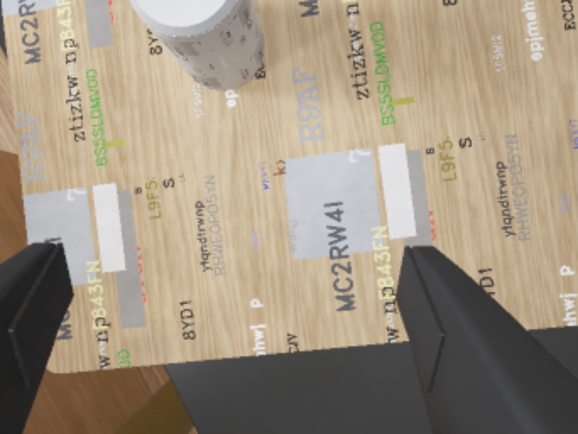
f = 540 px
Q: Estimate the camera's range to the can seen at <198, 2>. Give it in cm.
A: 29.4
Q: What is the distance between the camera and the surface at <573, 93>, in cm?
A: 39.9
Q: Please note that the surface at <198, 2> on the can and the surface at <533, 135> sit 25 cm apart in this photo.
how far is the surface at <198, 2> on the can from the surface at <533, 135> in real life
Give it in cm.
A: 25
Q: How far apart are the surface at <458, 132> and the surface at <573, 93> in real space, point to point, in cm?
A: 8.1
